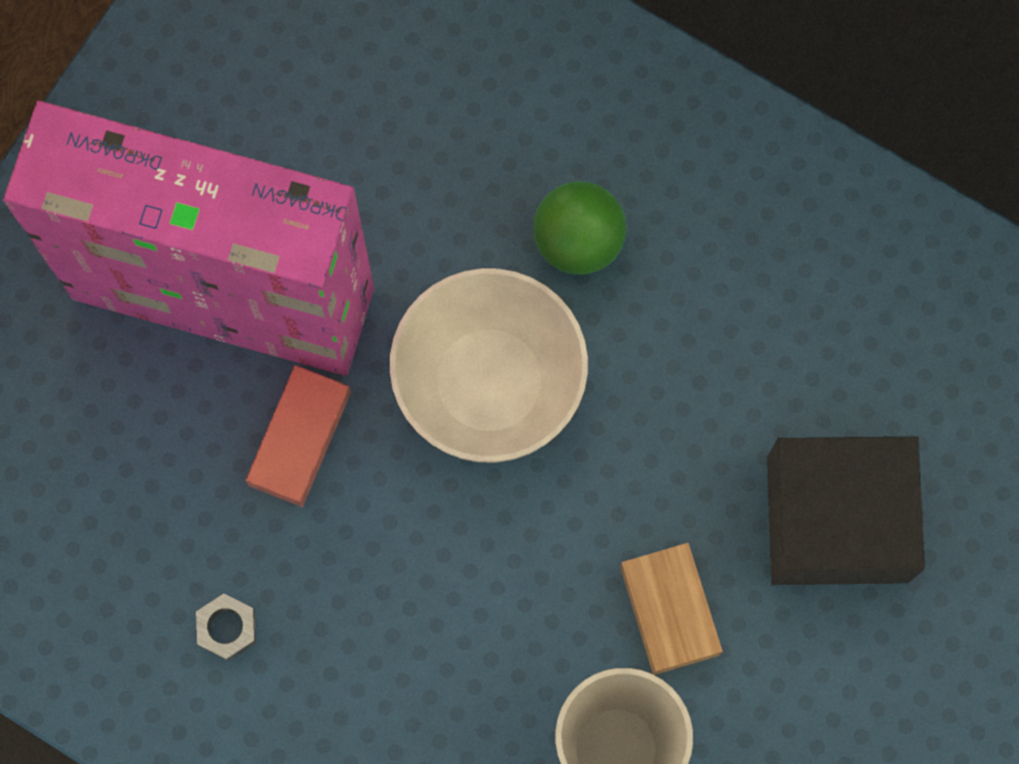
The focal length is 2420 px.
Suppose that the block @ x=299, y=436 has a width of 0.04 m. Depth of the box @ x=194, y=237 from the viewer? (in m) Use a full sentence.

The distance between the lens and the box @ x=194, y=237 is 1.37 m.

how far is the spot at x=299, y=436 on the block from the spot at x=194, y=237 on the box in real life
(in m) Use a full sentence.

As the crow flies, the spot at x=194, y=237 on the box to the spot at x=299, y=436 on the block is 0.22 m.

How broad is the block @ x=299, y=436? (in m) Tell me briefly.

The true width of the block @ x=299, y=436 is 0.04 m.

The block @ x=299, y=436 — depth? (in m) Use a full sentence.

The distance from the camera to the block @ x=299, y=436 is 1.56 m.

